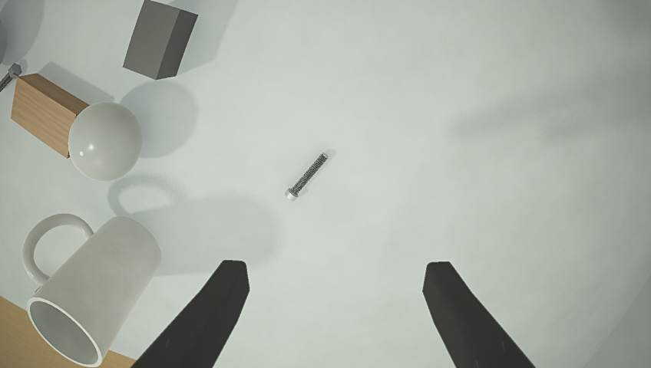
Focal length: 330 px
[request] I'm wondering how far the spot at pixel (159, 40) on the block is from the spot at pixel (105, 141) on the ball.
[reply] That's roughly 0.071 m.
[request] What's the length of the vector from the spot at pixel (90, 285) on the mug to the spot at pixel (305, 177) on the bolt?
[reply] approx 0.17 m
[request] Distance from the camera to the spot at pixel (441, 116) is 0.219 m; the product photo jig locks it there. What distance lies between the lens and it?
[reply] The stated value is 0.219 m.
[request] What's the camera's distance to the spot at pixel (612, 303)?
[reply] The camera is 0.313 m from the spot at pixel (612, 303).
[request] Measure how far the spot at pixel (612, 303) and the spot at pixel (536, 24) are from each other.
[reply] I get 0.404 m.
